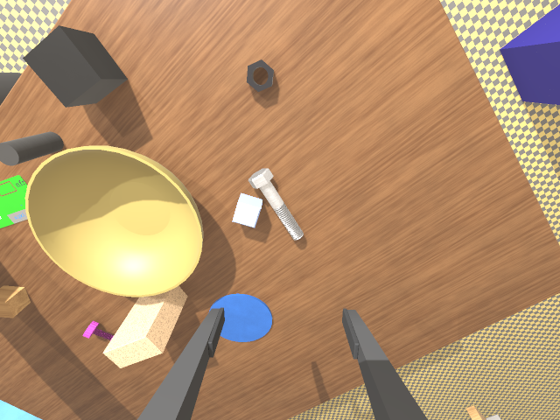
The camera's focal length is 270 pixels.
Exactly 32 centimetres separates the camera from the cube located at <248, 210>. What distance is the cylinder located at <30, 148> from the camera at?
27.5 centimetres
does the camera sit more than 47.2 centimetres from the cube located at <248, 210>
No
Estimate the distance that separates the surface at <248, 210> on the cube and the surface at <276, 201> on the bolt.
3.5 centimetres
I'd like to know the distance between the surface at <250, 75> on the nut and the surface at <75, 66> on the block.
15.4 centimetres
